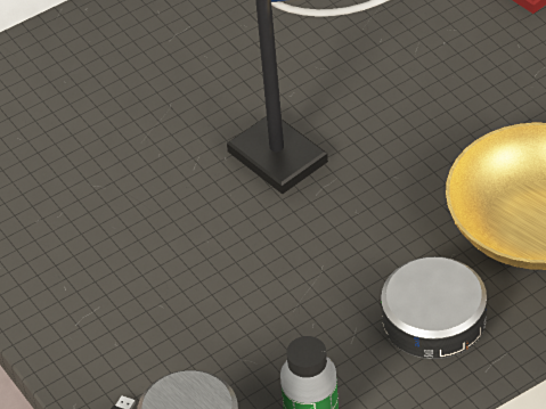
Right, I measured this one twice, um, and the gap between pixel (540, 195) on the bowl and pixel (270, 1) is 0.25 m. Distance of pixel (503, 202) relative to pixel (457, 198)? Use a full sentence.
Taking depth into account, pixel (457, 198) and pixel (503, 202) are 0.04 m apart.

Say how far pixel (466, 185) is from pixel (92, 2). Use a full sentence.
Pixel (466, 185) and pixel (92, 2) are 0.37 m apart.

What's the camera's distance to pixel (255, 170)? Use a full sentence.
The z-distance from the camera to pixel (255, 170) is 1.62 m.

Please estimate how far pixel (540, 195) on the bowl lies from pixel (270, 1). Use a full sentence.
The vector from pixel (540, 195) on the bowl to pixel (270, 1) has a length of 0.25 m.

